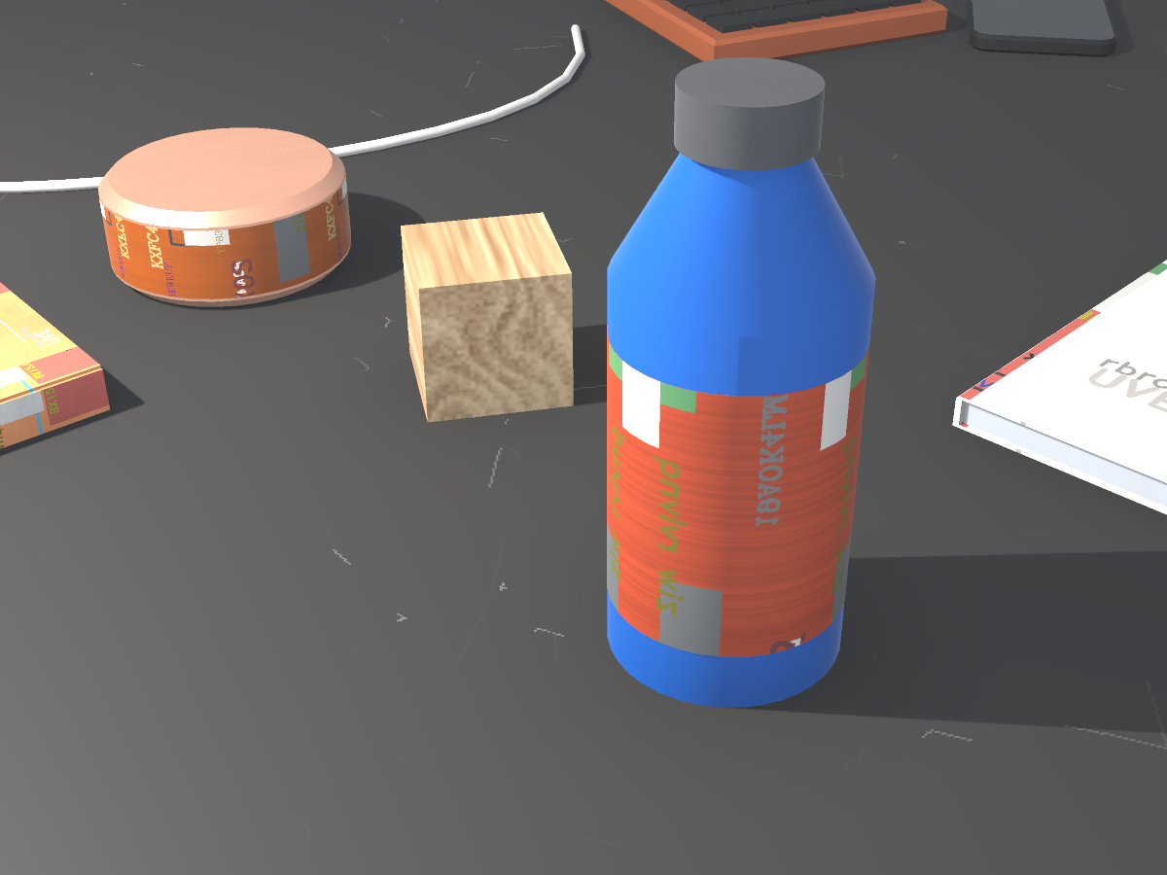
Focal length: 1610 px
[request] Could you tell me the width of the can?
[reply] Something like 8.2 centimetres.
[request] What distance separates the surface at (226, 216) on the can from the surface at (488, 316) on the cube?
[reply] roughly 11.6 centimetres
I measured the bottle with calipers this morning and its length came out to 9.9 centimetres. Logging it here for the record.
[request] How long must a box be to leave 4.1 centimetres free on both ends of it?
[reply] That comes to 18.1 centimetres.
